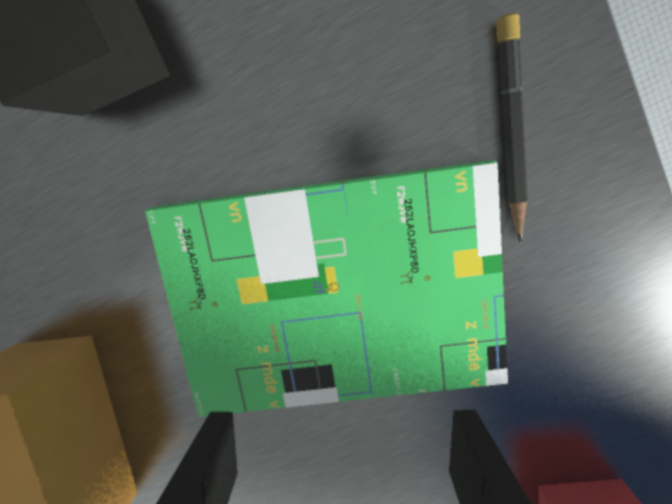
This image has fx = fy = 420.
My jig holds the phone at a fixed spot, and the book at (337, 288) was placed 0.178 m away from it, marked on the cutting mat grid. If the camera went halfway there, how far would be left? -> That would be 0.089 m.
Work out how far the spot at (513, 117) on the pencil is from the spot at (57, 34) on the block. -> Straight line: 0.157 m.
